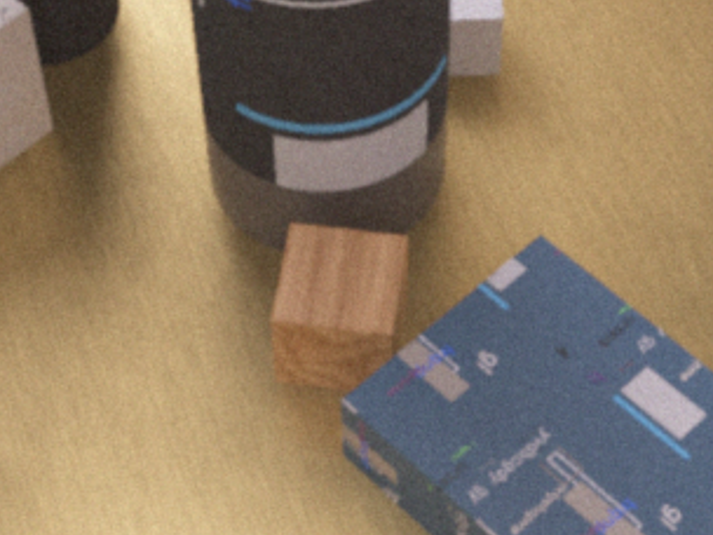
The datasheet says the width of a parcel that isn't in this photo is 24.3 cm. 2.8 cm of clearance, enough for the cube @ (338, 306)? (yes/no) no
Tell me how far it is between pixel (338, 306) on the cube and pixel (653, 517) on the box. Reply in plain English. The Euclidean distance from pixel (338, 306) on the cube to pixel (653, 517) on the box measures 12.4 cm.
